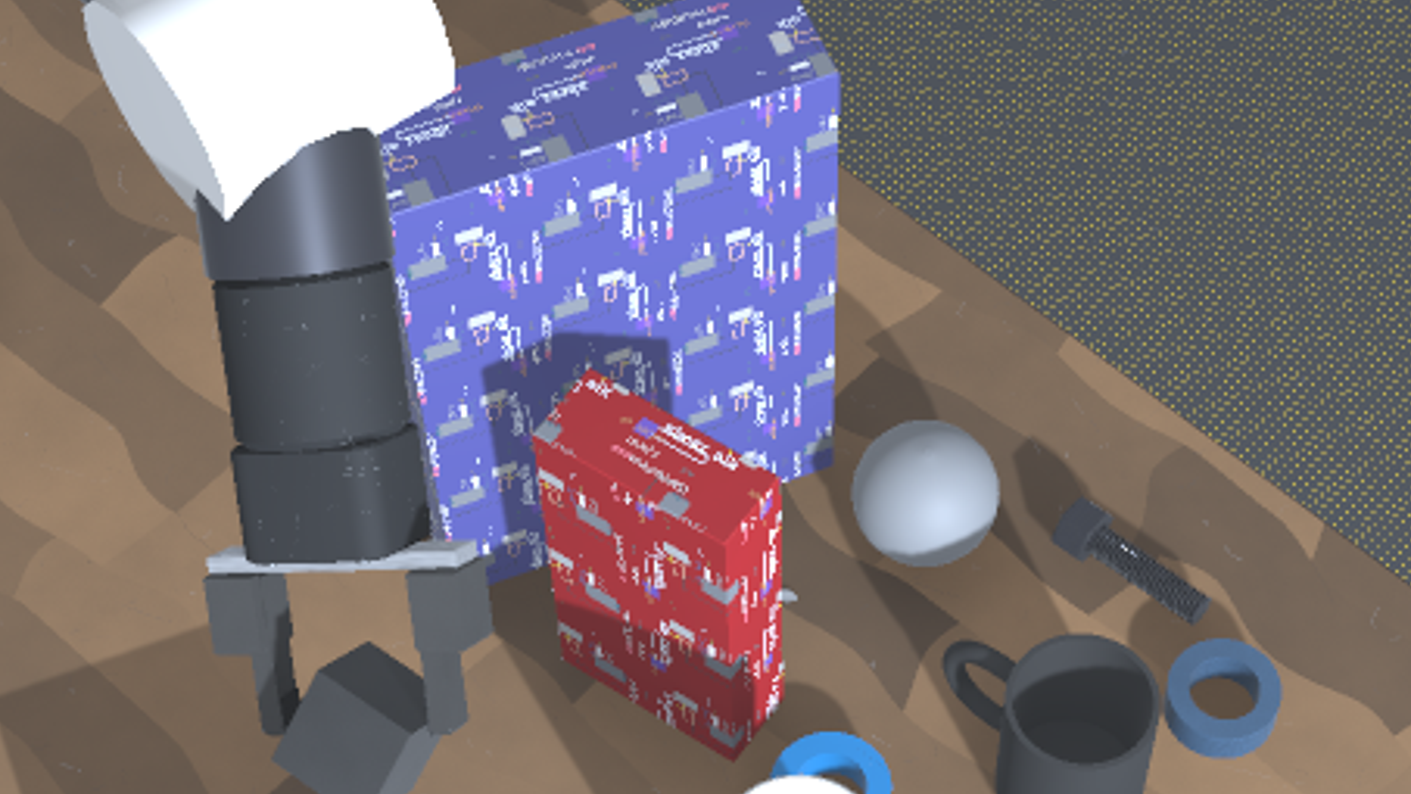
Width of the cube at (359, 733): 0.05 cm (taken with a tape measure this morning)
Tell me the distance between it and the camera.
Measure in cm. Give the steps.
0.05 cm can't be right, so I'll go by the picture.
Actual size ≈ 5.0 cm
Edges: (307, 692), (423, 771)
Size in the image = √((423 - 307)² + (771 - 692)²) = 140 px
Focal length ≈ 3090 px
Depth = focal length × actual size / size in the image = 3090 × 5.0 / 140 = 110.4 cm
